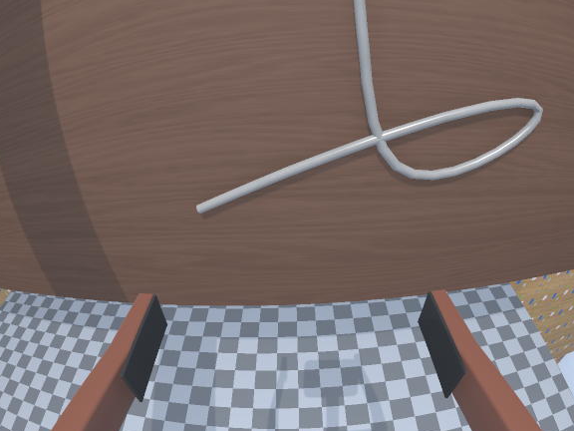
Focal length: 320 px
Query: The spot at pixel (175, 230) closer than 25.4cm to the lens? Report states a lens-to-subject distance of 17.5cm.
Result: Yes.
